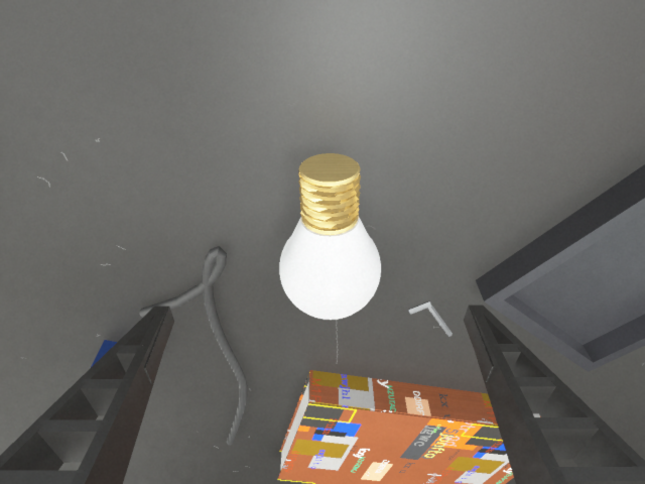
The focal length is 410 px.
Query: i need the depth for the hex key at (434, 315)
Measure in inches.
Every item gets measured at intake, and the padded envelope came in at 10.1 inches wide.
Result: 10.1 inches
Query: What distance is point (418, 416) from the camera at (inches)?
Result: 11.6 inches
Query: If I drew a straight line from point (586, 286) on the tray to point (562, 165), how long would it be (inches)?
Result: 3.5 inches
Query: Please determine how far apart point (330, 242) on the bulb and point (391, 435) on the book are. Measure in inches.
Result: 8.3 inches
